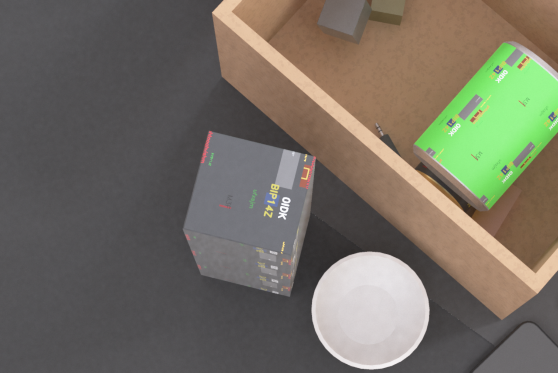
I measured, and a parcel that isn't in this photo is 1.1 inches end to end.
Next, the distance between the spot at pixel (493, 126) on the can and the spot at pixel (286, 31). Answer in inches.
9 inches
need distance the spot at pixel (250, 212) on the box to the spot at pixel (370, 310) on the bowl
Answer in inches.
9.4 inches
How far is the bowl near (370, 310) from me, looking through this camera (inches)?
46.6 inches
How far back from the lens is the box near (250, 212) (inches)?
38.5 inches
